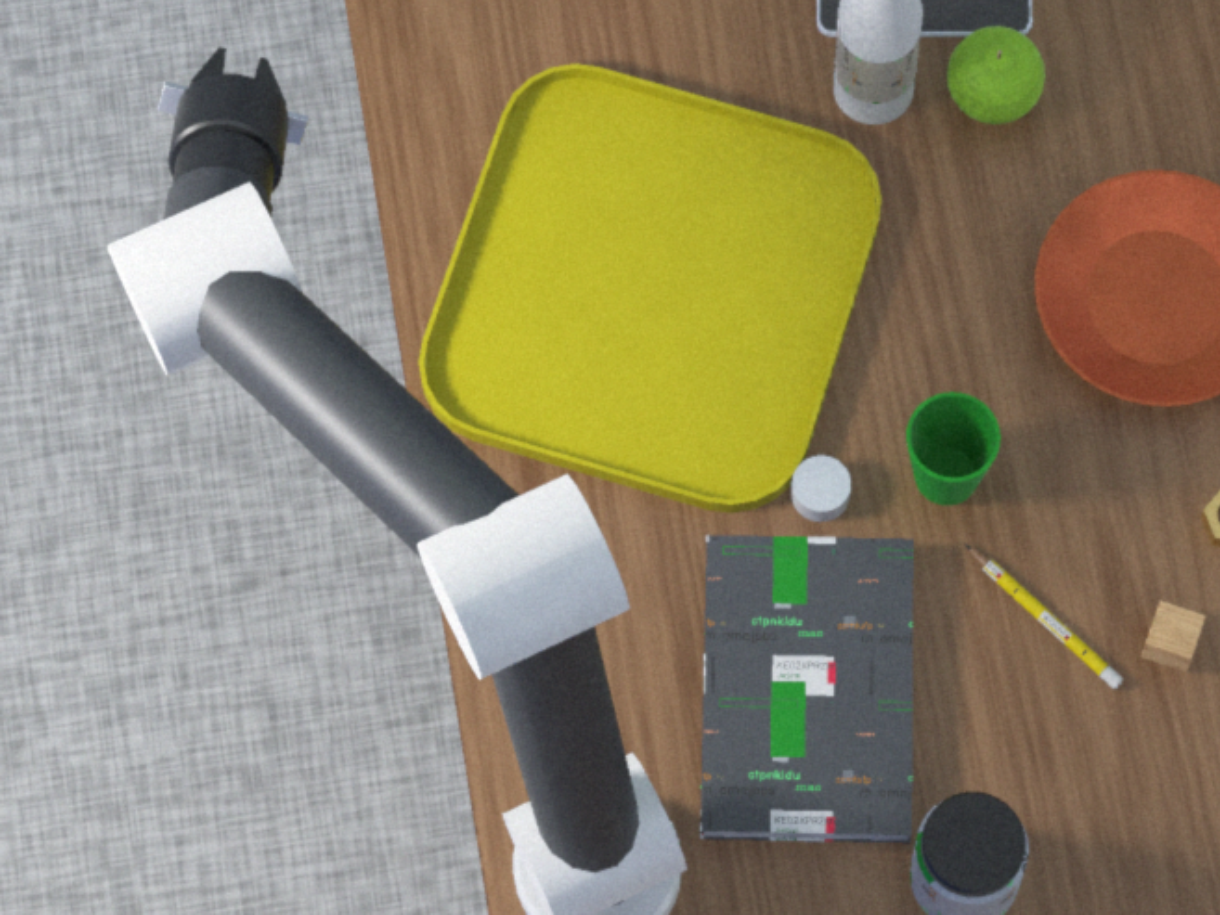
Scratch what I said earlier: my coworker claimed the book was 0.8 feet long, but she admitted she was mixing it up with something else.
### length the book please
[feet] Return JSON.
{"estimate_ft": 0.7}

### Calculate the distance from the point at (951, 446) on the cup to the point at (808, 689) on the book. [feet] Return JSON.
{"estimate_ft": 0.7}

